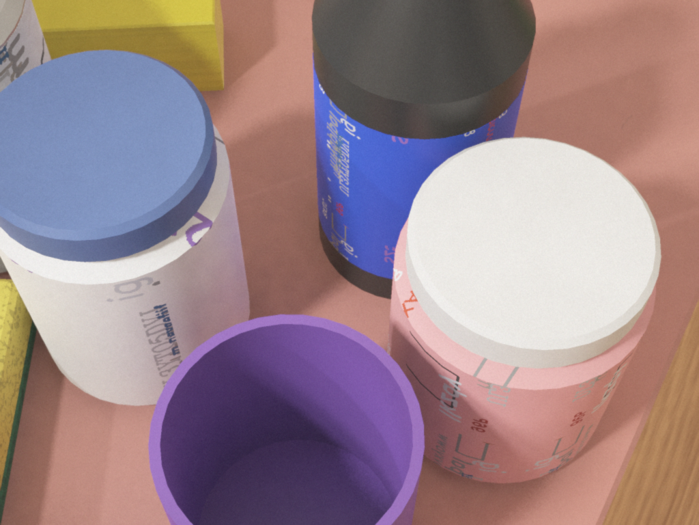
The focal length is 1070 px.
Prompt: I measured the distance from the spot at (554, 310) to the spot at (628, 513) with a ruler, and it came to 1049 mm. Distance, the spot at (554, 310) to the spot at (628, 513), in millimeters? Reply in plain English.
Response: 1049 mm, going by the figure you gave.

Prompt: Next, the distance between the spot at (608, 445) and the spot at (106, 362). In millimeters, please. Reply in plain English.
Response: 202 mm

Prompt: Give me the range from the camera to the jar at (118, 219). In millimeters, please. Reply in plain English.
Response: 339 mm from the camera.

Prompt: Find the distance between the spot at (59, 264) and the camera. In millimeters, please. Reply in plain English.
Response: Depth: 353 mm.

